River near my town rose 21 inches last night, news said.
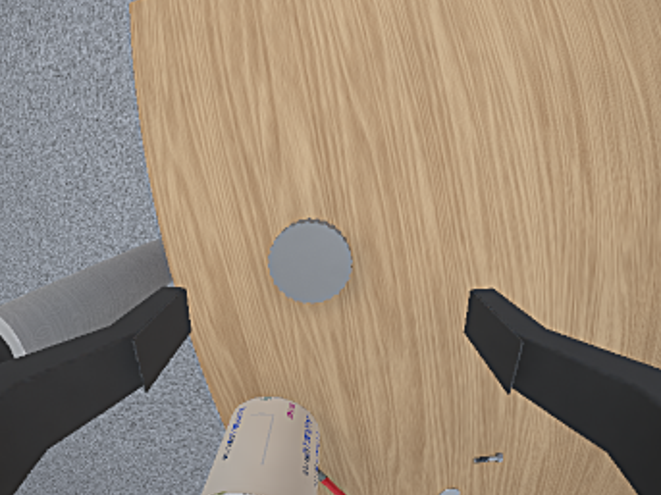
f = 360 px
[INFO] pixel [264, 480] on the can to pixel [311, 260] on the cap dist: 5.4 inches
